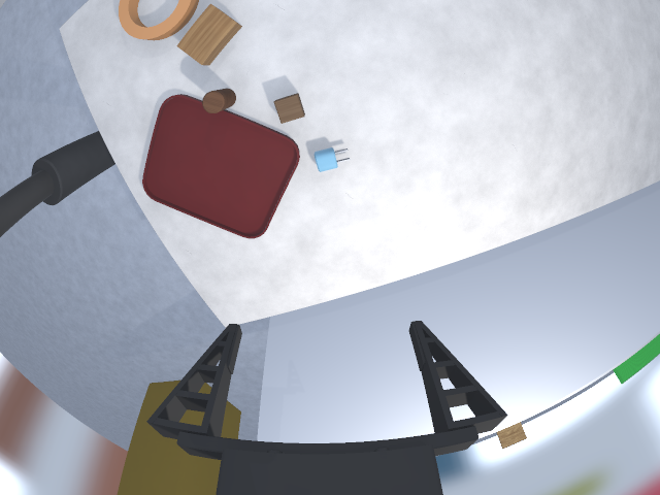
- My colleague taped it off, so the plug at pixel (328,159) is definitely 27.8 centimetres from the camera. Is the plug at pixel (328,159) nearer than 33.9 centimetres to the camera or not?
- Yes.
